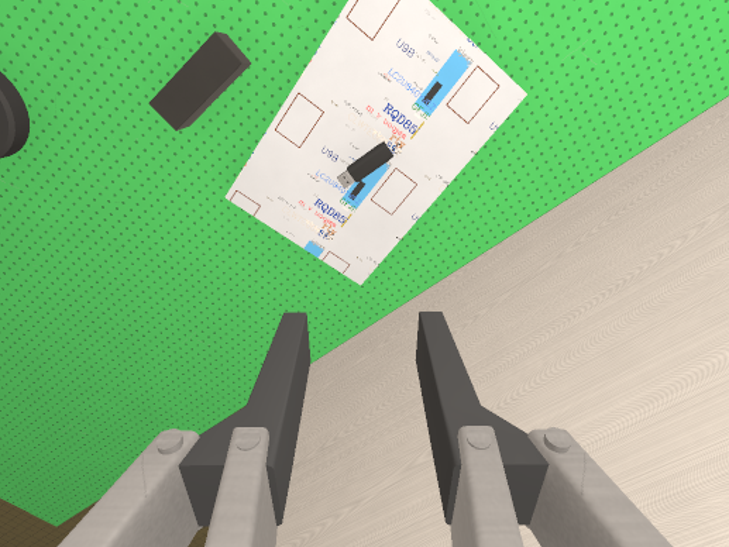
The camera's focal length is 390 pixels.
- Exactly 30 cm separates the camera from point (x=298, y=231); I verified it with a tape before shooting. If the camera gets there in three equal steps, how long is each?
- 10 cm
